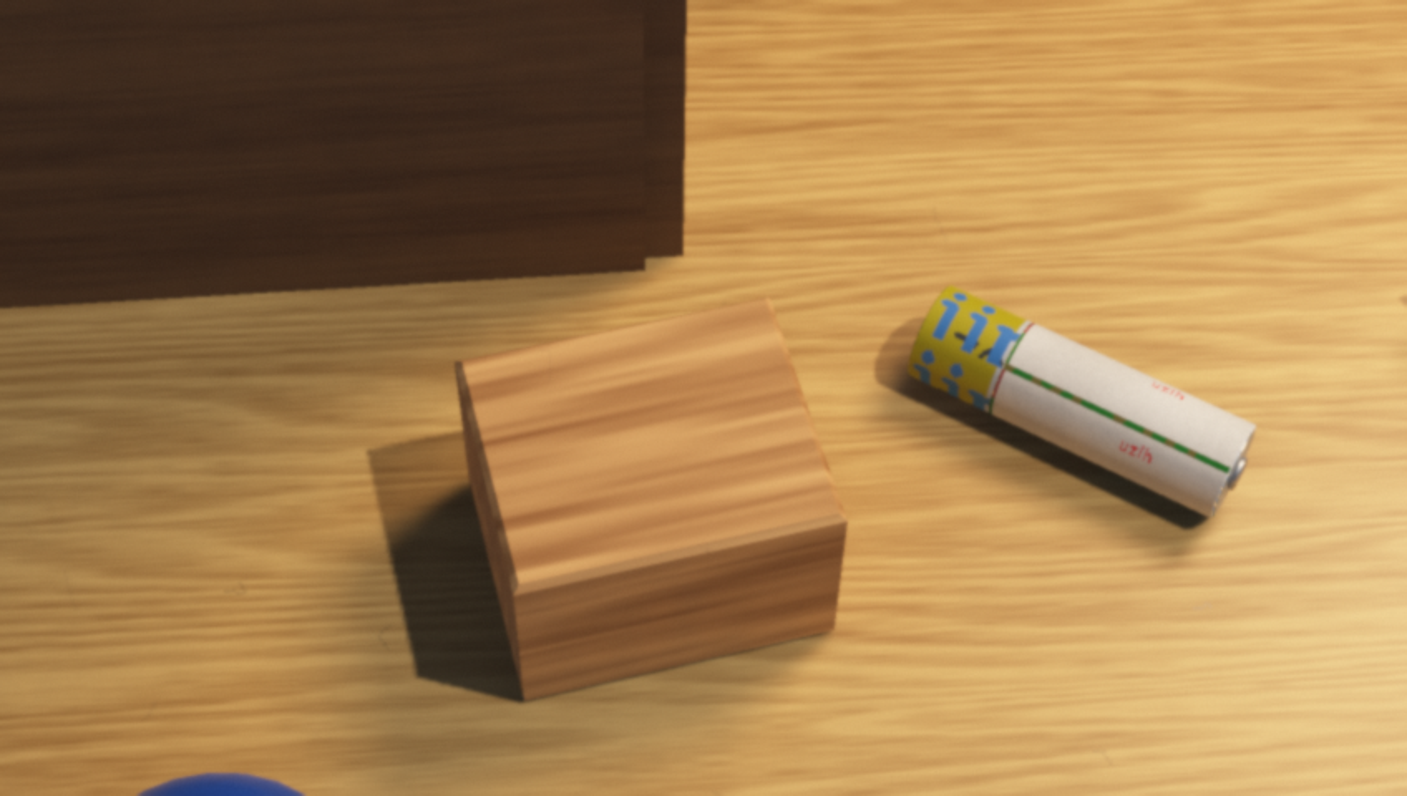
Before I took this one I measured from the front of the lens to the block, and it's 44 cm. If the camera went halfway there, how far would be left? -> 22 cm
